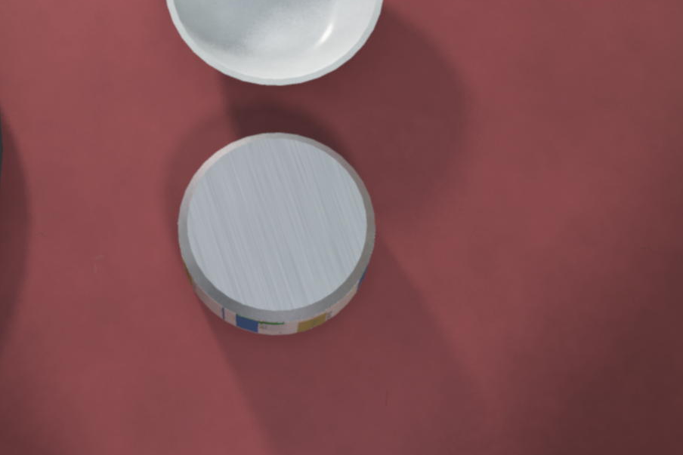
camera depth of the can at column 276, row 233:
65.2 cm
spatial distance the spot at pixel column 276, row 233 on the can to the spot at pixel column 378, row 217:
6.1 cm
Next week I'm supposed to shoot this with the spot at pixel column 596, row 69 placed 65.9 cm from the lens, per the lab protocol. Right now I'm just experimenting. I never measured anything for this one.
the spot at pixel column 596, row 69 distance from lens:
72 cm
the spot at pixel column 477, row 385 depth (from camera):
67.5 cm
